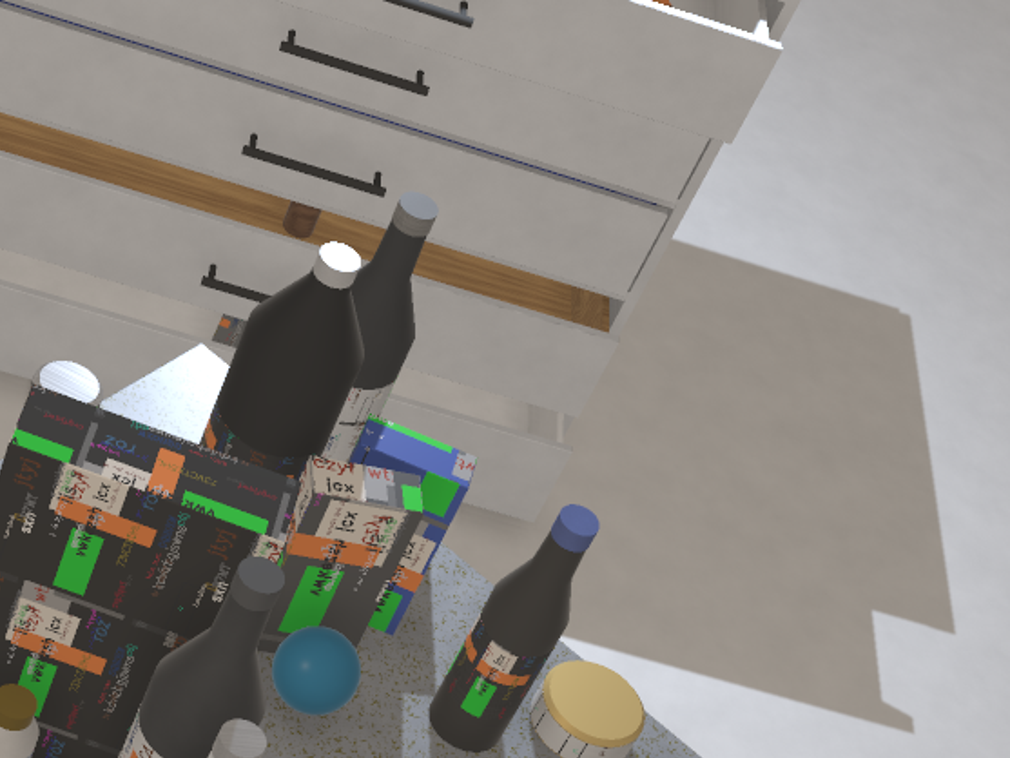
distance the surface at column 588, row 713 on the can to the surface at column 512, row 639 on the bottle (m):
0.14
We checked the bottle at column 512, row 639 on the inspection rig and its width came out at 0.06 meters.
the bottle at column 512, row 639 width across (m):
0.06
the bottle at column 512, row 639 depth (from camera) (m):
1.85
